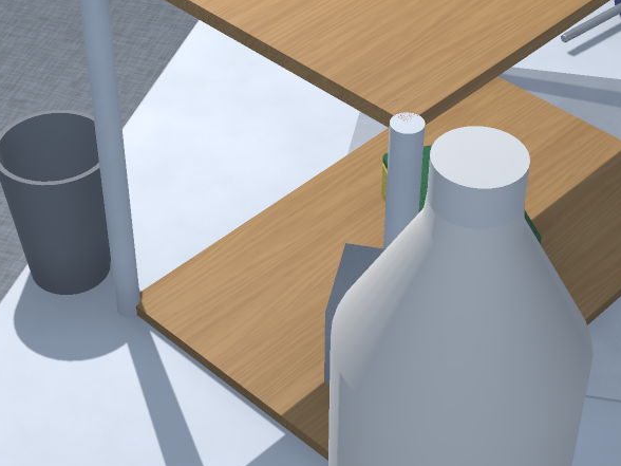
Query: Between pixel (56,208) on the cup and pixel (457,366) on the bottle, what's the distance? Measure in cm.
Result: 38.1
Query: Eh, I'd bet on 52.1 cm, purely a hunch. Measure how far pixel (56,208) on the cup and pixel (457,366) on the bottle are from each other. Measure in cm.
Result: 38.1
